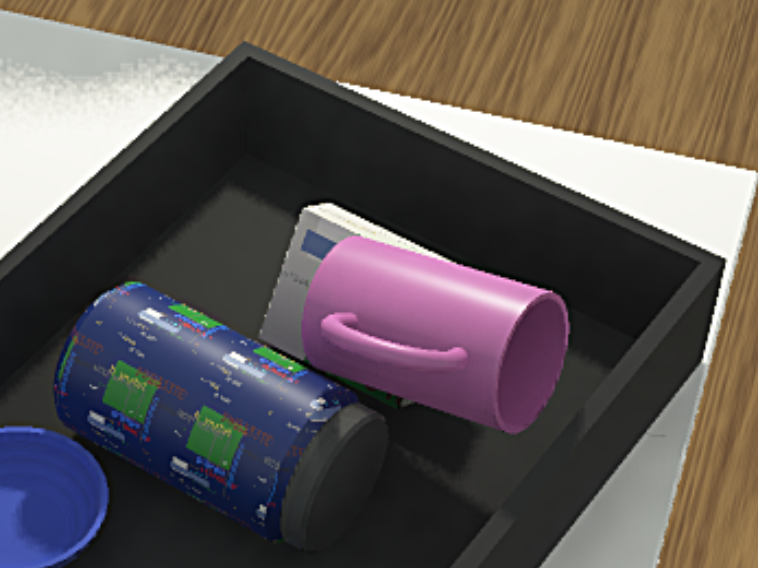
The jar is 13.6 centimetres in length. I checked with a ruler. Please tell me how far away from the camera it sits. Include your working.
Actual size = 13.6 cm, as given
Edges: (69, 340), (368, 495)
Apparent size = sqrt((368 - 69)**2 + (495 - 340)**2) = 337 px
Focal length ~ 2200 px
Depth = focal length * actual size / apparent size = 2200 * 13.6 / 337 = 88.8 cm
